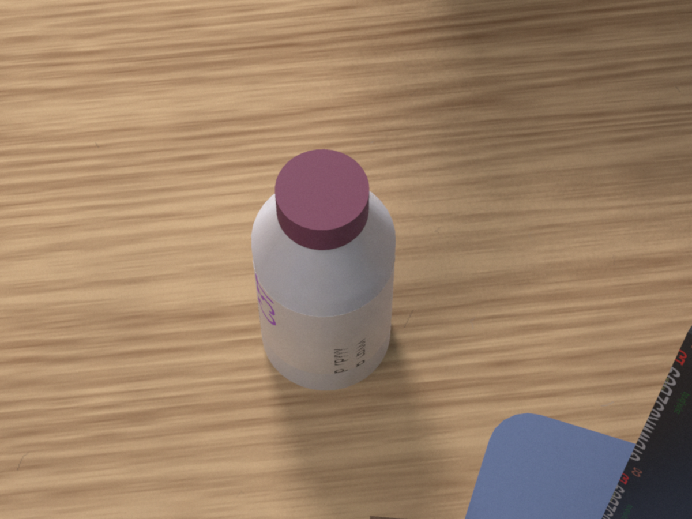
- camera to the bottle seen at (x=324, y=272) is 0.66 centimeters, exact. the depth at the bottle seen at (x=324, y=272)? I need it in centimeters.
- I think there's been a mix-up: it looks like 48.4 centimeters, not 0.66 centimeters.
